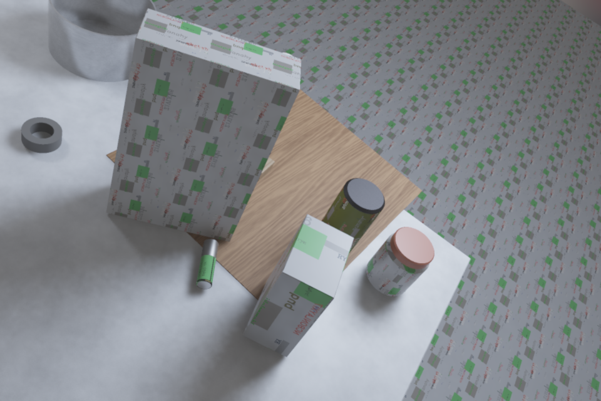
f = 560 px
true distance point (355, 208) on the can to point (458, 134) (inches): 85.1
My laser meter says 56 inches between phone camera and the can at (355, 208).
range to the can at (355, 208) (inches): 56
